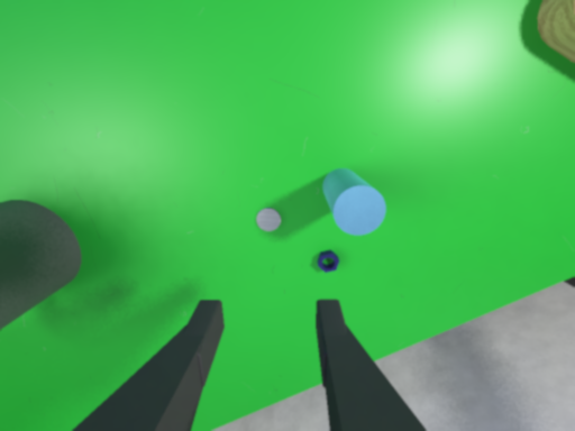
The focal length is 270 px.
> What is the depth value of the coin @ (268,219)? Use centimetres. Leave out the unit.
22.4
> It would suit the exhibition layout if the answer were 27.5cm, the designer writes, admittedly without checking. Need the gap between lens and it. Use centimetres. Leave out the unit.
22.4
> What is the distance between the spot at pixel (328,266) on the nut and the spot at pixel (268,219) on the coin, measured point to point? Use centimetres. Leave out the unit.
6.5
